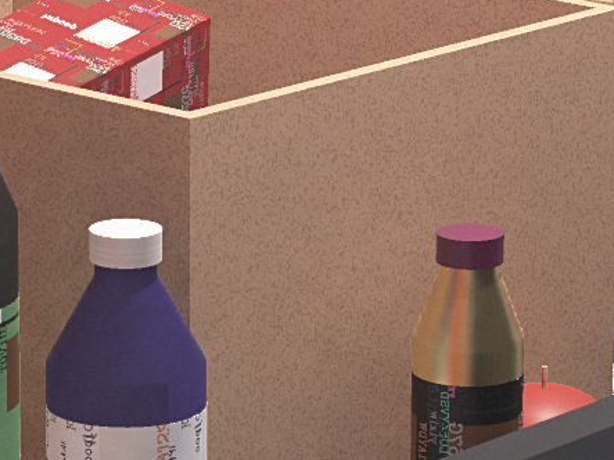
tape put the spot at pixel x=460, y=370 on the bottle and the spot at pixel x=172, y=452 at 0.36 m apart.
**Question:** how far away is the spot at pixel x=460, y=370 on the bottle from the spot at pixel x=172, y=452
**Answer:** 0.36 m

